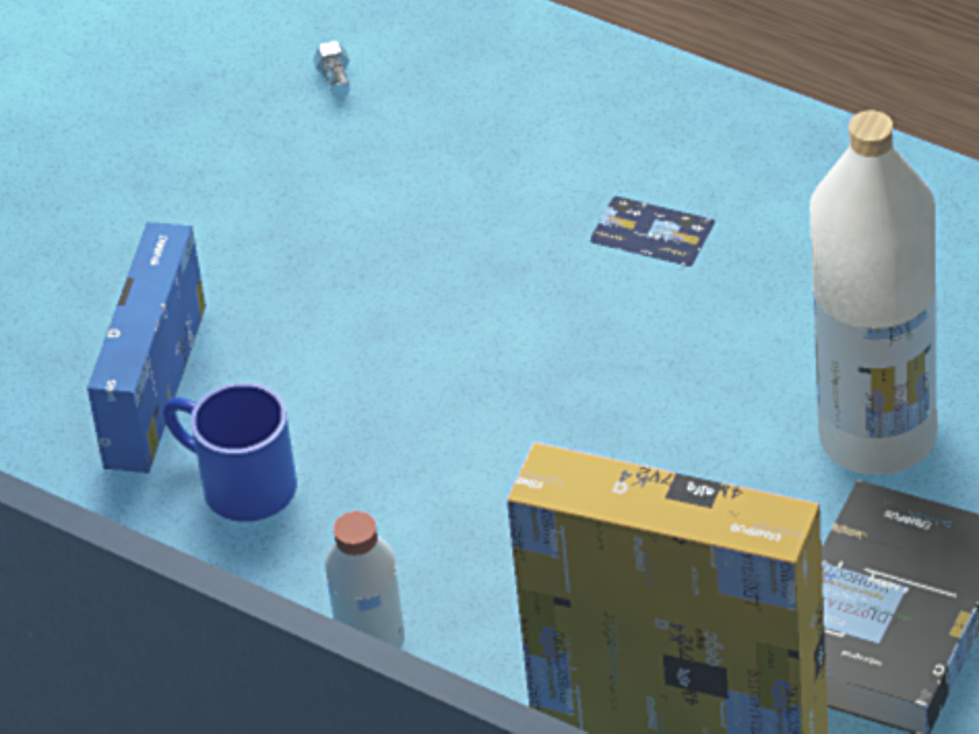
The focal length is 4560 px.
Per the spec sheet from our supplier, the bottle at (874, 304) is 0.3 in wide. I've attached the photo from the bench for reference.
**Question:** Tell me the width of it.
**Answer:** That 0.3 in doesn't fit this picture. I'd estimate 0.3 feet.

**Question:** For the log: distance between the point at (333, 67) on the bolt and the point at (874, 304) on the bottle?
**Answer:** About 2.1 feet apart.

